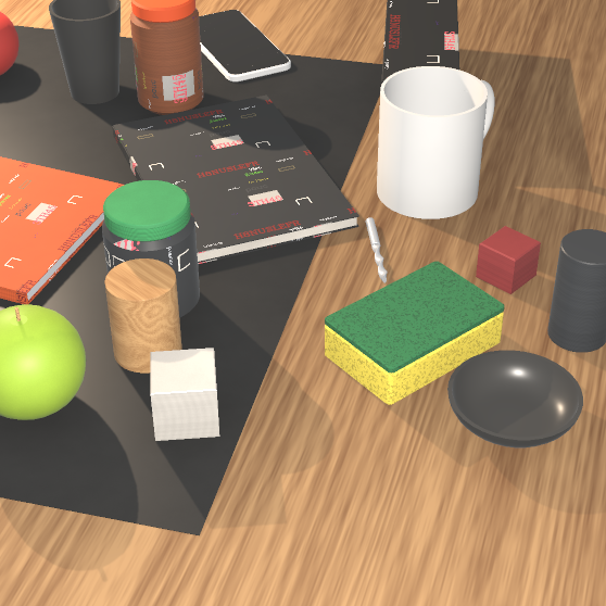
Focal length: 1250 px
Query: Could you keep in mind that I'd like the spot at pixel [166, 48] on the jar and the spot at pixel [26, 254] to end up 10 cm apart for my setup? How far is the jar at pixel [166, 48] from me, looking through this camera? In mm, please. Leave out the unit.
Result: 1171
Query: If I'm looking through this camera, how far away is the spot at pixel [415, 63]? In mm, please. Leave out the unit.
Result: 1151
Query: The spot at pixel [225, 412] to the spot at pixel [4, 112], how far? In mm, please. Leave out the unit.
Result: 493
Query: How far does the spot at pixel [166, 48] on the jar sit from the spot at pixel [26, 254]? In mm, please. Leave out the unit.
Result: 268
